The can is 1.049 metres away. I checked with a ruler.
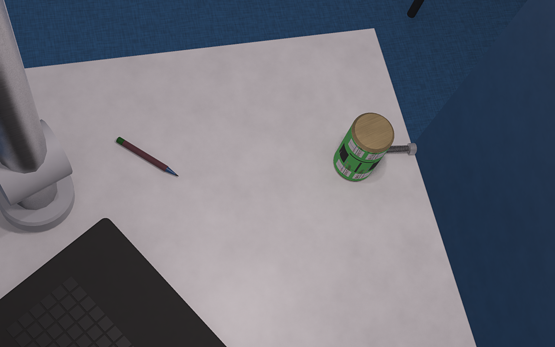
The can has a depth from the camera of 1.049 metres.
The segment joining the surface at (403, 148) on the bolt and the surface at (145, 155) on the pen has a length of 0.382 metres.
